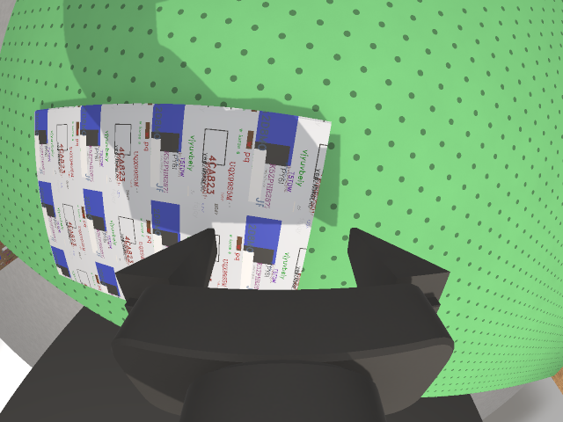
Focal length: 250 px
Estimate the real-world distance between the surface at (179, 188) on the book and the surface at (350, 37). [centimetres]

14.6 centimeters

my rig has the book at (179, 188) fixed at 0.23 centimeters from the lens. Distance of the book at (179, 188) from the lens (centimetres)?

It looks closer to 15.2 centimeters, so I'd double-check that 0.23 centimeters.

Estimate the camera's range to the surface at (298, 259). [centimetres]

16.7 centimeters

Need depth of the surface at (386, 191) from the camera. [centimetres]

16.3 centimeters

